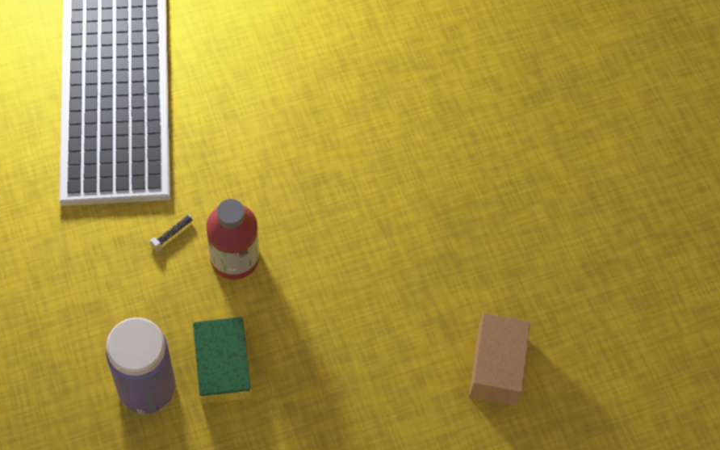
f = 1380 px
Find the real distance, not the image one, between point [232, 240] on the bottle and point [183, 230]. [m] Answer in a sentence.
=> A string stretched from point [232, 240] on the bottle to point [183, 230] would measure 0.12 m.
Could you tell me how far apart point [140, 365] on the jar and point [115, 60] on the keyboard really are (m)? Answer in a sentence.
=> The segment joining point [140, 365] on the jar and point [115, 60] on the keyboard has a length of 0.47 m.
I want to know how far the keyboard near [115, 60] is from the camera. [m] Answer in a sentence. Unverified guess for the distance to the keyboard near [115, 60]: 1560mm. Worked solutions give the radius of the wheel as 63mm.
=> The z-distance from the camera to the keyboard near [115, 60] is 1.7 m.
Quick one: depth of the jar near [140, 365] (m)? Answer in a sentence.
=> The jar near [140, 365] sits 1.4 m from the camera.
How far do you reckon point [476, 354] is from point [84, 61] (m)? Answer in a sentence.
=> Taking depth into account, point [476, 354] and point [84, 61] are 0.61 m apart.
